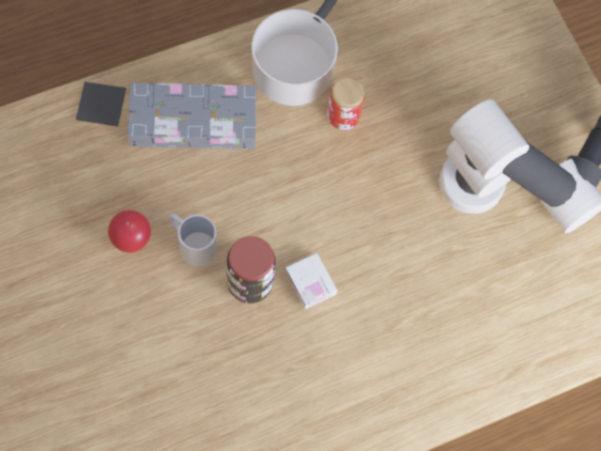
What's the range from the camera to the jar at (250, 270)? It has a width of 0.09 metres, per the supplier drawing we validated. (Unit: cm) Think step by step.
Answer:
True size: about 9.0 cm (given)
Edges: (226, 269), (274, 269)
Size in pixels = 274 - 226 = 48 px
Focal length: about 1190 px
Distance = focal length * true size / size in pixels = 1190 * 9.0 / 48 = 223.1 cm
